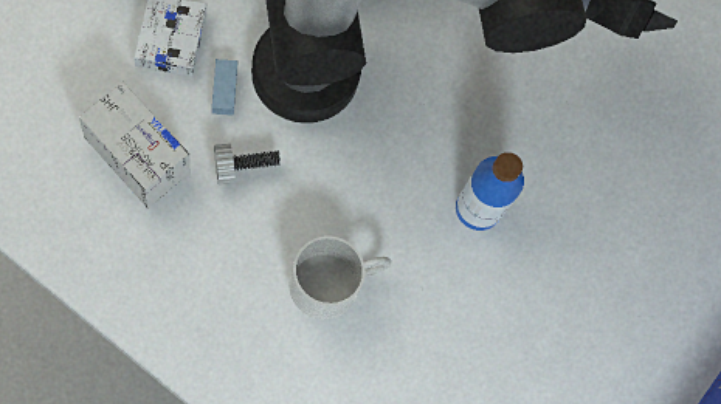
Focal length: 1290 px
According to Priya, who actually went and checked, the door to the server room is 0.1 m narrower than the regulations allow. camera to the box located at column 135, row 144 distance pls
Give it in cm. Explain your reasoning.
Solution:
Real span ≈ 7.8 cm
Edges: (110, 167), (160, 122)
Apparent span = √((160 - 110)² + (167 - 122)²) = 67 px
Depth = focal length · real span / apparent span = 1290 · 7.8 / 67 = 150.2 cm
